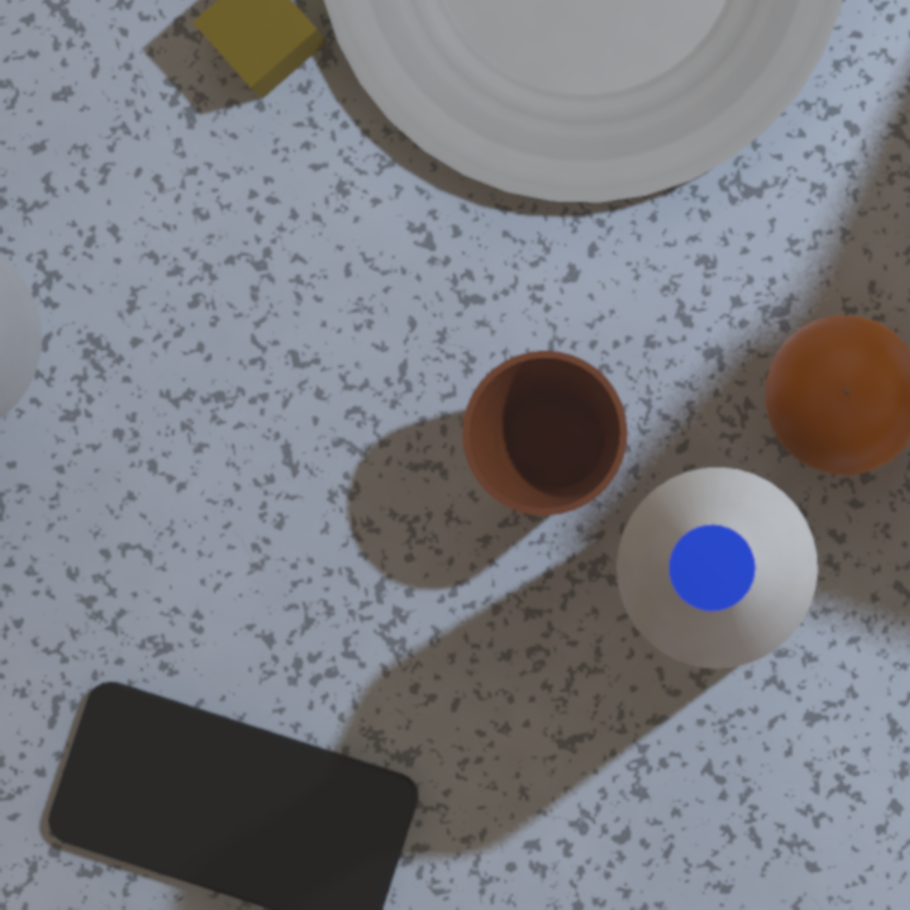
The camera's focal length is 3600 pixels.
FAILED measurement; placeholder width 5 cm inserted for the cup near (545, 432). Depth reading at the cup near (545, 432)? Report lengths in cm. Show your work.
Actual size ≈ 6.7 cm
Edge pixels: (462, 433), (626, 433)
Apparent size = 626 − 462 = 164 px
Depth = focal length × actual size / apparent size = 3600 × 6.7 / 164 = 147.1 cm
